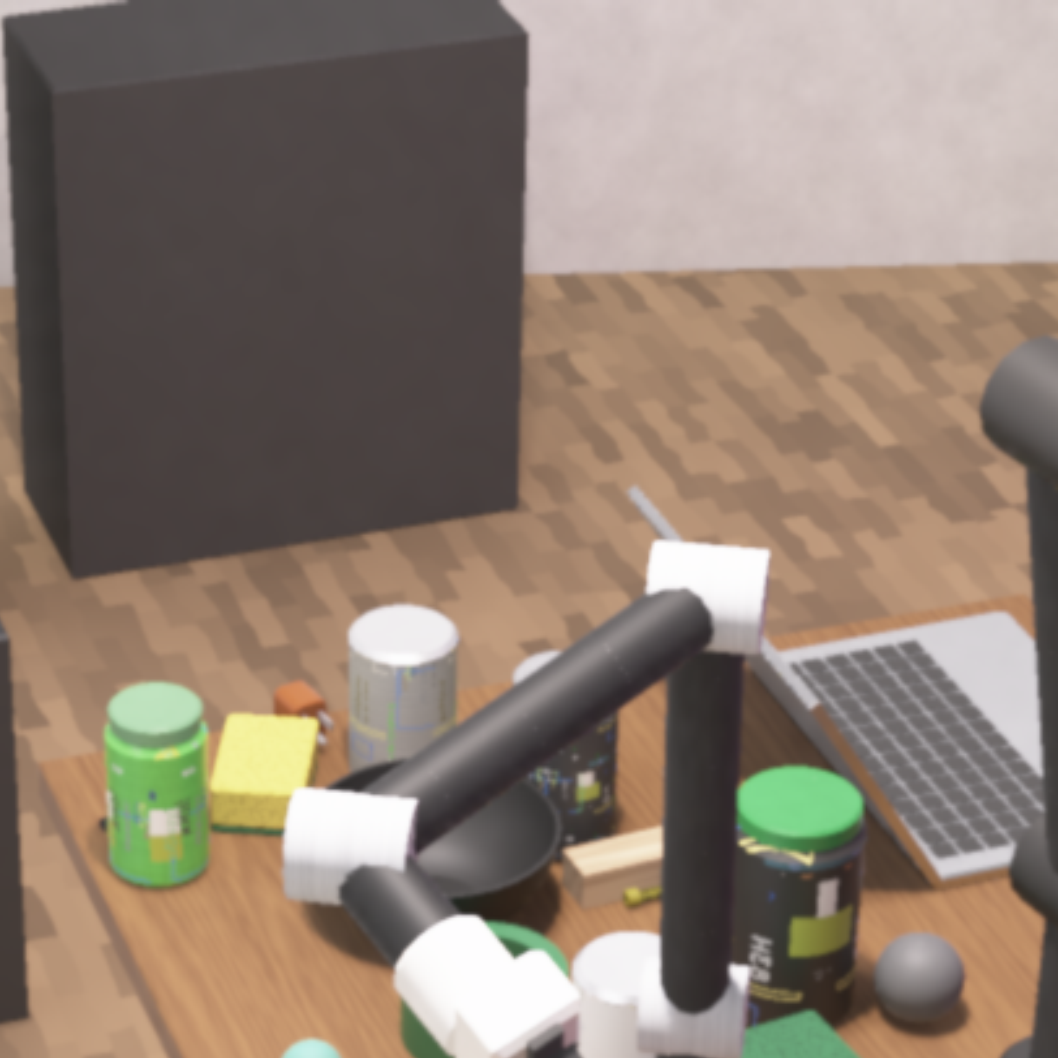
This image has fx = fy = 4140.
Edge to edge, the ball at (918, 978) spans 5 cm.
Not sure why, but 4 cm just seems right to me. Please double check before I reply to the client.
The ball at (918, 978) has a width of 5 cm.
